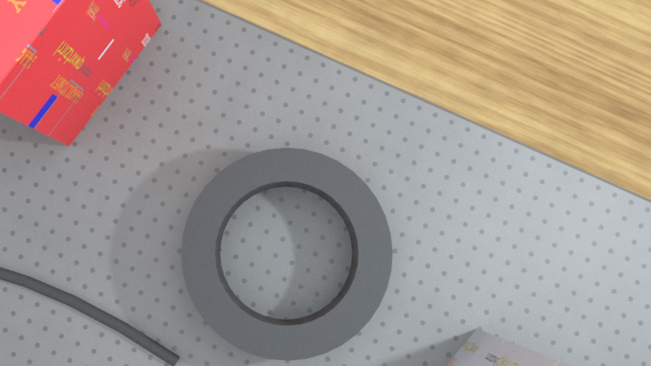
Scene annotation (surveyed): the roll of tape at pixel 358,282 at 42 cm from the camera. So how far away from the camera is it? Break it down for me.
Distance from the camera = 42.0 cm, as given
No estimate is needed, so the answer is 42.0 cm.
